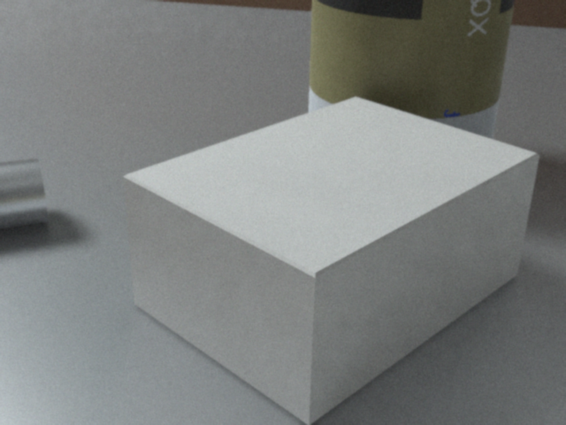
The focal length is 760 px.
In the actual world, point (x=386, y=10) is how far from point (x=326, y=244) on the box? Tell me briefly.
About 135 mm, straight-line.
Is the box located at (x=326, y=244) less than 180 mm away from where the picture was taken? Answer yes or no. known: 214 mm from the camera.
no
